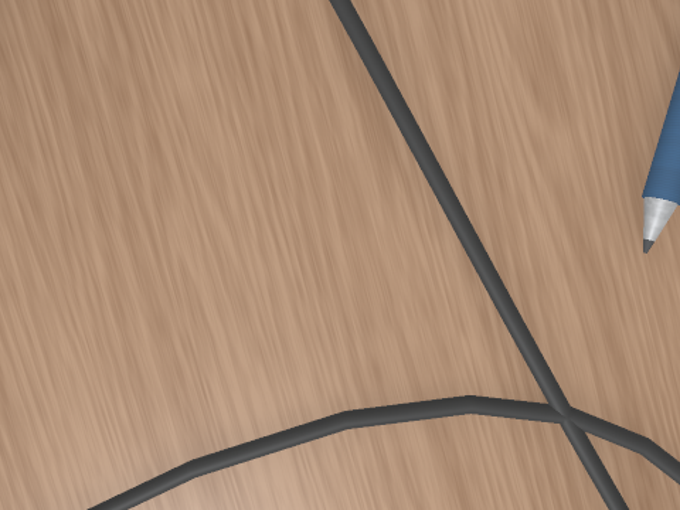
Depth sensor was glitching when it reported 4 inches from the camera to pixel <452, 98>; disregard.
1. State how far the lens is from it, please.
5.4 inches.
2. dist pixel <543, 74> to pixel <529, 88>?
0.2 inches.
